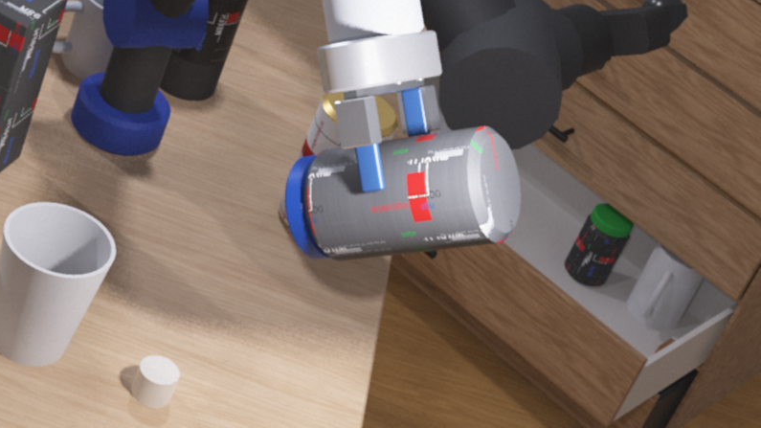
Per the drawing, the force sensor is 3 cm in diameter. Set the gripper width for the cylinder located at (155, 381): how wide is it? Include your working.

Depth ≈ 139.3 cm
Edge pixels: (136, 374), (173, 388)
Size in pixels = sqrt((173 - 136)^2 + (388 - 374)^2) = 40 px
Focal length ≈ 1940 px
Real size = depth * size in pixels / focal length = 139.3 * 40 / 1940 = 2.9 cm
